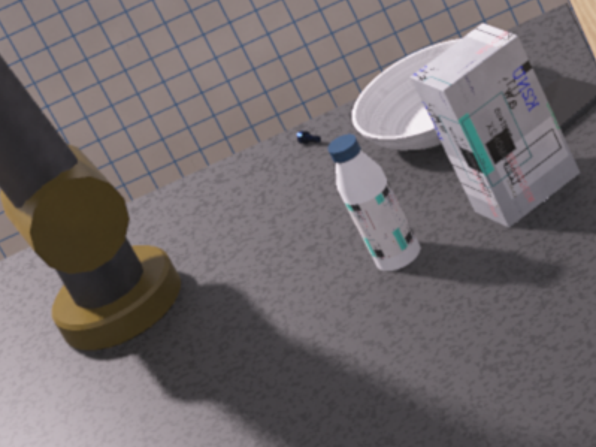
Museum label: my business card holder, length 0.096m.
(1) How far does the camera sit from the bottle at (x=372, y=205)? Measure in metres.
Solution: That's 2.59m.
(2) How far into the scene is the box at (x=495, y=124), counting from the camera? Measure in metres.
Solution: 2.56m from the camera.
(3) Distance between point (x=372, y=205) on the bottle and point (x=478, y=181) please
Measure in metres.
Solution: That's roughly 0.11m.
